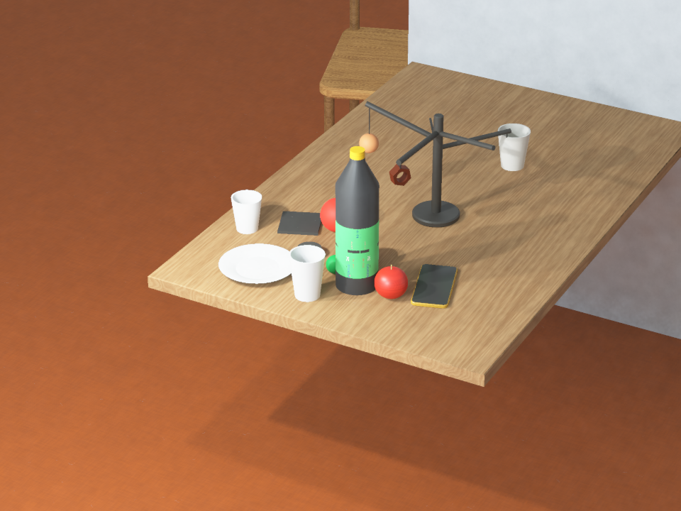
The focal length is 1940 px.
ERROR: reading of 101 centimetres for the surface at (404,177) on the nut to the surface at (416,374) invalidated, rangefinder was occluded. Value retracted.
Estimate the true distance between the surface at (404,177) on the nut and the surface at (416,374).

86 centimetres.

